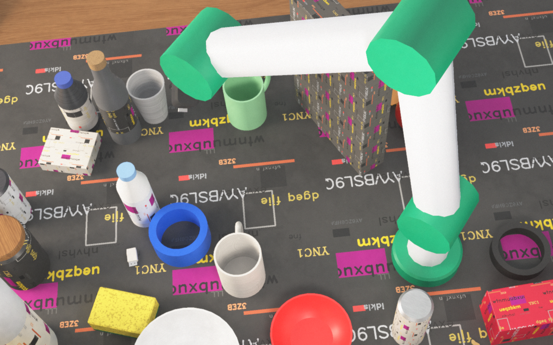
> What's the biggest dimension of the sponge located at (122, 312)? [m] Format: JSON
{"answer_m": 0.1}
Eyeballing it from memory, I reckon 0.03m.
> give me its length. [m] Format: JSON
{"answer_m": 0.1}
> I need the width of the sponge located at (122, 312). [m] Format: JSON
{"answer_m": 0.07}
